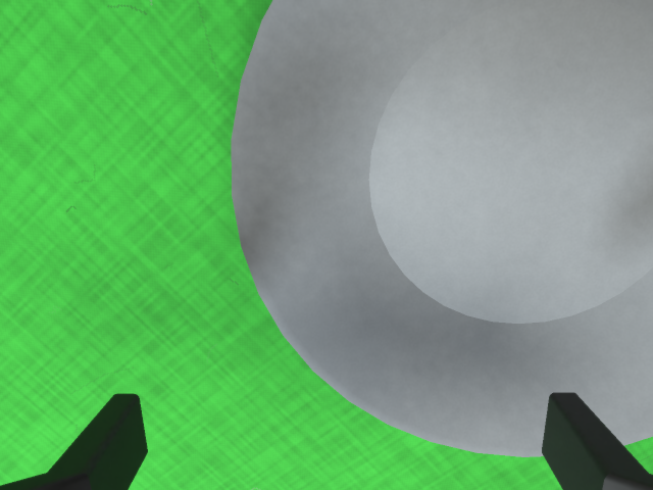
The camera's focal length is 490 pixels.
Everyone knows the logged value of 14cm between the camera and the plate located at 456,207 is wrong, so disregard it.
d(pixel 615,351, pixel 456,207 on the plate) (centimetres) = 6.3
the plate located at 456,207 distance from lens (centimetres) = 13.7
